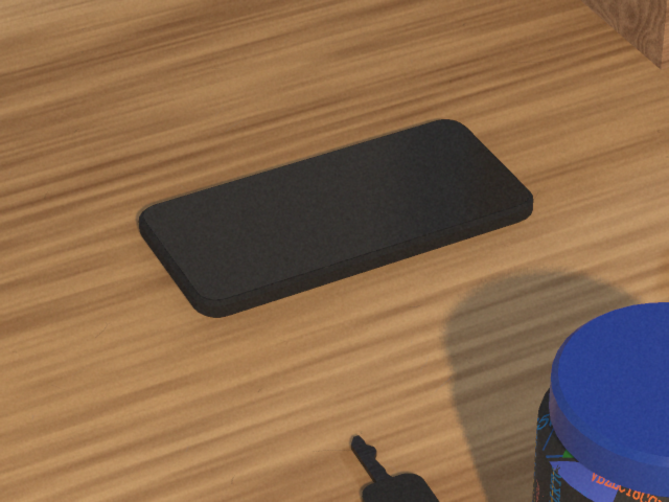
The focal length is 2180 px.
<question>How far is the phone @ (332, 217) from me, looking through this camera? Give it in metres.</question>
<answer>About 0.833 meters</answer>
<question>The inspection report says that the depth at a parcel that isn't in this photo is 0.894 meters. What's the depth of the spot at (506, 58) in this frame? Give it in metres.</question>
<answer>About 0.936 meters</answer>
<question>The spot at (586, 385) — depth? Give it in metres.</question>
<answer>About 0.621 meters</answer>
